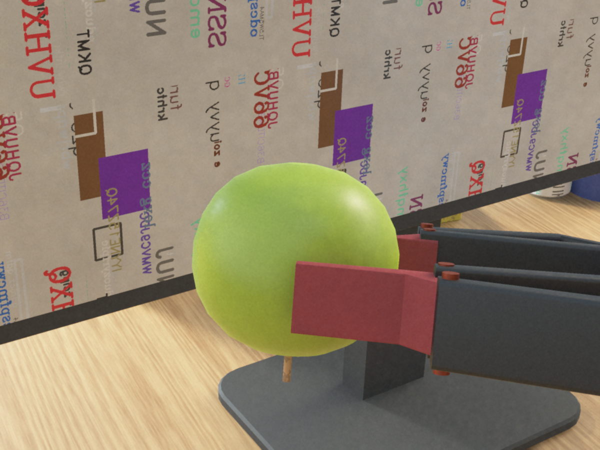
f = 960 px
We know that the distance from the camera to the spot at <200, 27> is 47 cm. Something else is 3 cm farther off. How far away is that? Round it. 50 cm
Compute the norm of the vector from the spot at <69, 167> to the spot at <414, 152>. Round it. About 22 cm
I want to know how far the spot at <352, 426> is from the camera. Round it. About 64 cm
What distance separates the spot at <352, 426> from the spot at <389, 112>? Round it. About 22 cm
